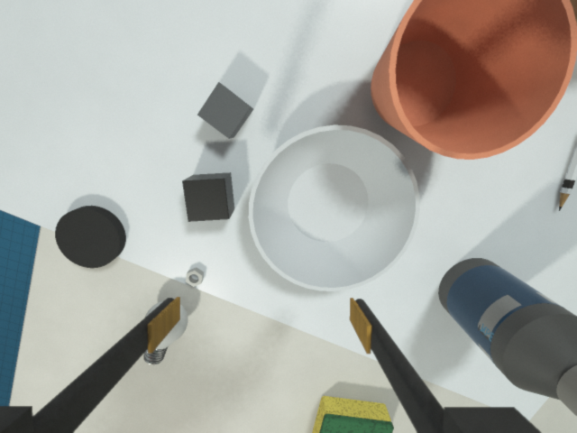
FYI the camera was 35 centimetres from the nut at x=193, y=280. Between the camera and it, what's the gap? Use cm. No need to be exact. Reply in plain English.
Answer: 35 centimetres.
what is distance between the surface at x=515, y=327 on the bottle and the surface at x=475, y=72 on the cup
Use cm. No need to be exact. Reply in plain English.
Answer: Straight line: 22 centimetres.
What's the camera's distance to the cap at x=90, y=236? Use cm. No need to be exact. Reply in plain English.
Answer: That's 32 centimetres.
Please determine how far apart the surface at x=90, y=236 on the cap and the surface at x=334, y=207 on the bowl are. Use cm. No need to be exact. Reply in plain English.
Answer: 25 centimetres
